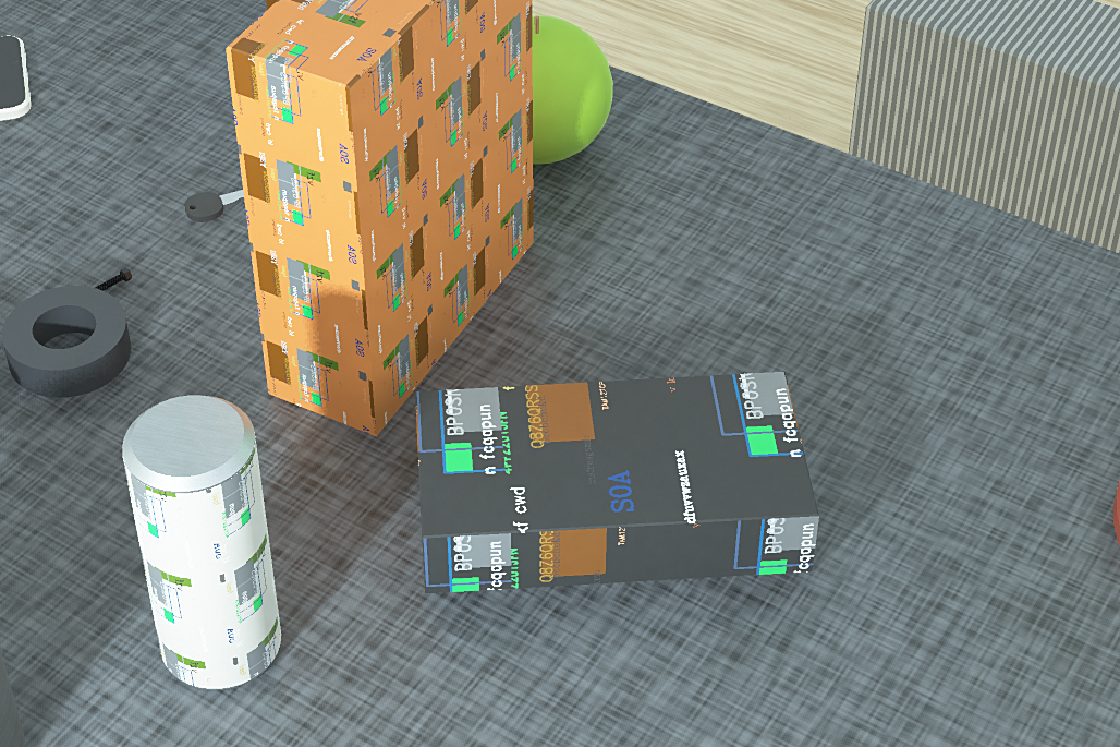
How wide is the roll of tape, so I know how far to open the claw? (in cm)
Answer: Looks like 6.1 cm.
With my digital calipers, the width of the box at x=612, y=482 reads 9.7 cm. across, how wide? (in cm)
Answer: That's given as 9.7 cm.
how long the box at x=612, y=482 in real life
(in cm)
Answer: 17.4 cm.
